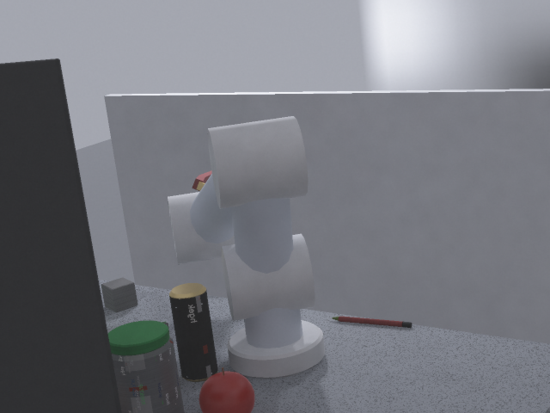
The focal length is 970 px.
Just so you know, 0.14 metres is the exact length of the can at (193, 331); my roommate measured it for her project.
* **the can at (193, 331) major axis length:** 0.14 metres
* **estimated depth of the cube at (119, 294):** 1.69 metres
